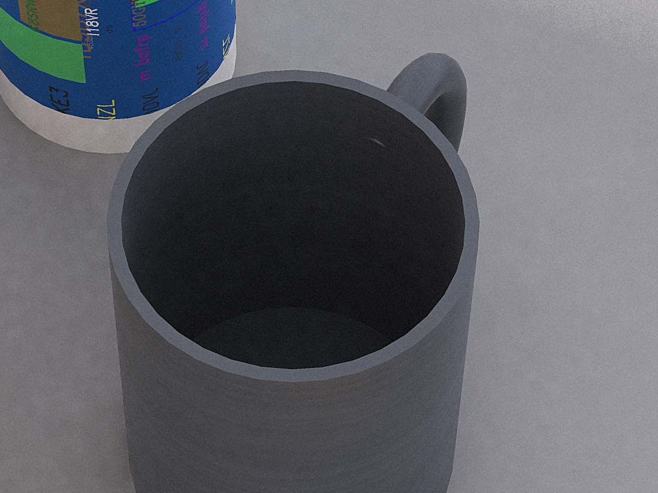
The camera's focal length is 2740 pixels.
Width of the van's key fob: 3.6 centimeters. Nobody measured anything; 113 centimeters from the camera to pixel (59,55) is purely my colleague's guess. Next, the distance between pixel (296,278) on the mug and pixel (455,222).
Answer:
Around 8 centimeters.
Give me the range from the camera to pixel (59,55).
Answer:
It's 66.3 centimeters away.
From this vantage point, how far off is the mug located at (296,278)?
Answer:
That's 65.6 centimeters.
